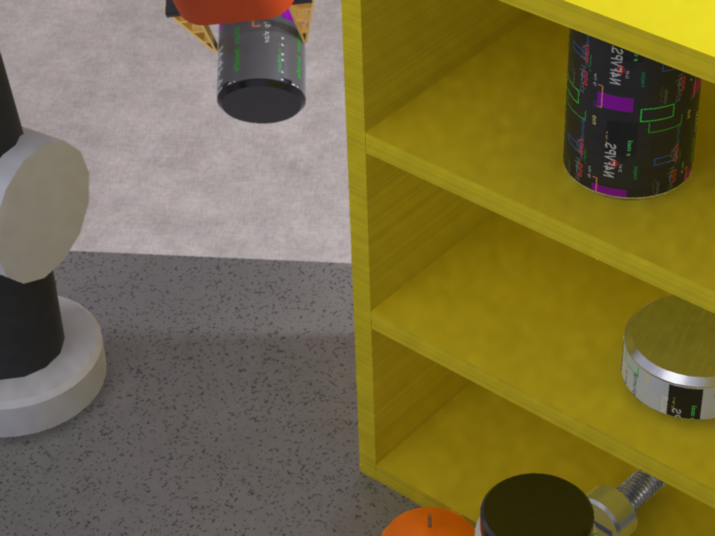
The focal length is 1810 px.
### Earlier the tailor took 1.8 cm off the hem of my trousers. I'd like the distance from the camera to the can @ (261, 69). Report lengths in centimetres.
148

